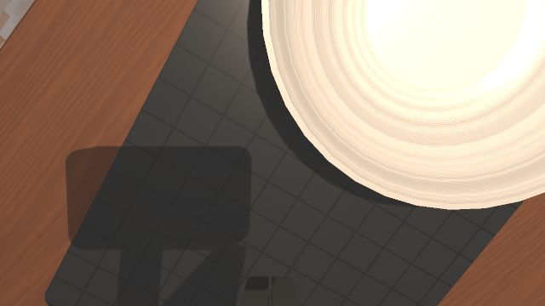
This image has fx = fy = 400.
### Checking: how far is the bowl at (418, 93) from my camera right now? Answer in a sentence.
The camera is 8.9 inches from the bowl at (418, 93).

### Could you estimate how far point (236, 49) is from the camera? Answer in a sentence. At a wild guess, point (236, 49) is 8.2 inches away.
I'd say 8.9 inches.

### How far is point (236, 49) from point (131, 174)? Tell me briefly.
Approximately 3.9 inches.

